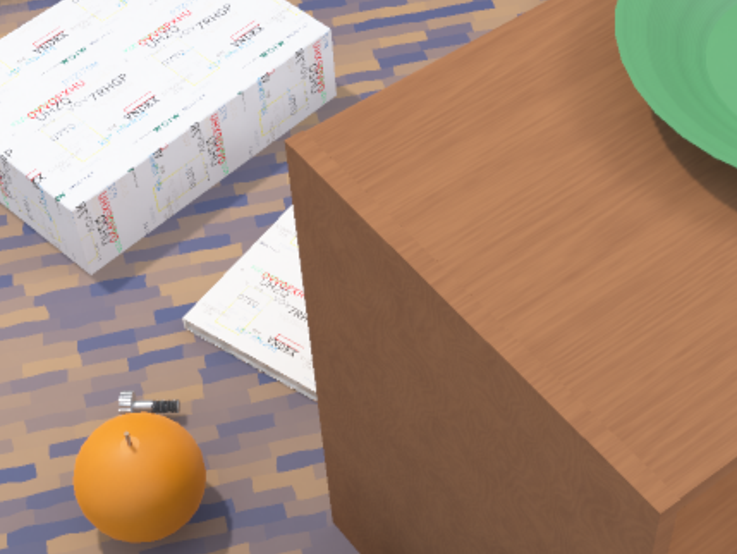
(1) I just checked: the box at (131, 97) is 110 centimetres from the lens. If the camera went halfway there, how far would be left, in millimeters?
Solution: It works out to 550 millimeters.
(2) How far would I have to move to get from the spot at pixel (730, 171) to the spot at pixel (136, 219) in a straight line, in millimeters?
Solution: It comes to 535 millimeters.
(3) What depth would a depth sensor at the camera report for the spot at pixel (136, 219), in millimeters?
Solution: The camera is 1088 millimeters from the spot at pixel (136, 219).
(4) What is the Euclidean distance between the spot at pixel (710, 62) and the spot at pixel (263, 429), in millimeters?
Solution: Straight line: 422 millimeters.
